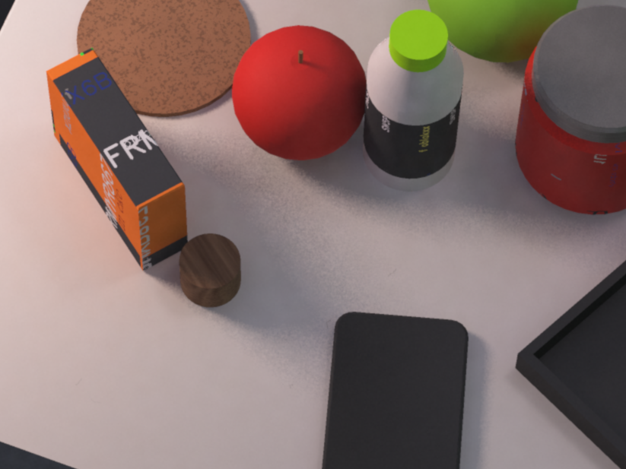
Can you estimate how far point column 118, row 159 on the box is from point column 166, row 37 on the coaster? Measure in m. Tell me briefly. Close to 0.14 m.
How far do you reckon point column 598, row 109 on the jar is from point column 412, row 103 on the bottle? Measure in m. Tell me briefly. Roughly 0.1 m.
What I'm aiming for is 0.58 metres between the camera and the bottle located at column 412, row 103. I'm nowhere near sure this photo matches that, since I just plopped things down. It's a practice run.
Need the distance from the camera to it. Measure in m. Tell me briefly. 1.6 m or so.
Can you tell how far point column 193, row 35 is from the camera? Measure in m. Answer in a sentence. Its depth is about 1.72 m.
